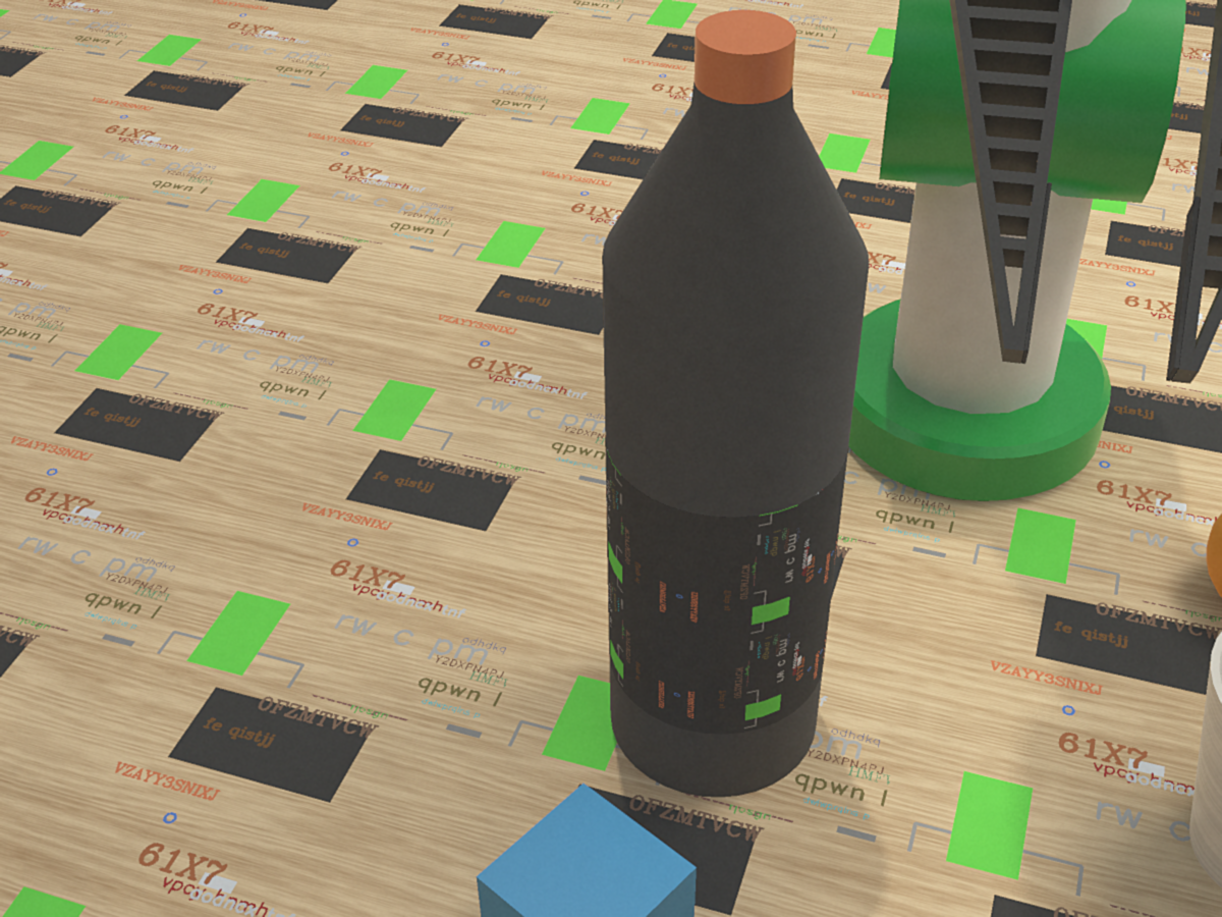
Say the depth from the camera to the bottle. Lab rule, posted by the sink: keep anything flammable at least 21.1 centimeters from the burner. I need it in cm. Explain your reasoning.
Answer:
Actual span ≈ 8.5 cm
Edge pixels: (604, 389), (851, 417)
Span in the image = √((851 − 604)² + (417 − 389)²) = 249 px
Focal length ≈ 1560 px
Distance from the camera = focal length × actual span / span in the image = 1560 × 8.5 / 249 = 53.3 cm
